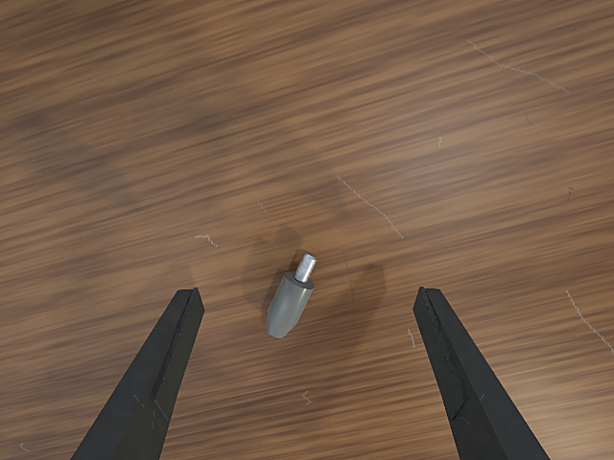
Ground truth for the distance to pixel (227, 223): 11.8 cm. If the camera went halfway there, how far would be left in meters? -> That comes to 0.059 metres.
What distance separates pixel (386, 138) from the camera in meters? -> That's 0.109 metres.
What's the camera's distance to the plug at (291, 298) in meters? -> The camera is 0.11 metres from the plug at (291, 298).
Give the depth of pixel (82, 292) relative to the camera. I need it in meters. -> Depth: 0.126 metres.
